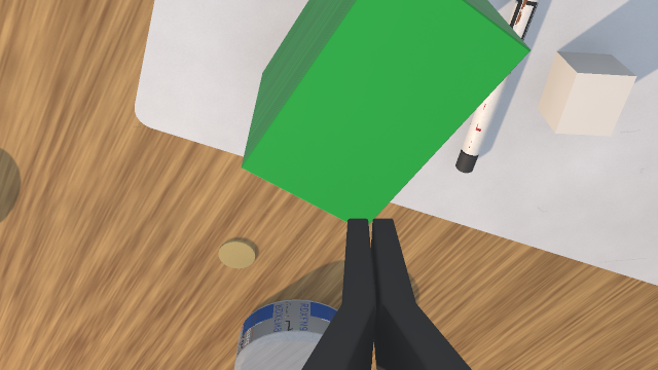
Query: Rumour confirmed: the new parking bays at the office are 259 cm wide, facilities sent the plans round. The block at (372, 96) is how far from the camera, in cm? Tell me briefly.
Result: Maybe 18 cm.
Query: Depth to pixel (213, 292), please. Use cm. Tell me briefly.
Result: Approximately 36 cm.
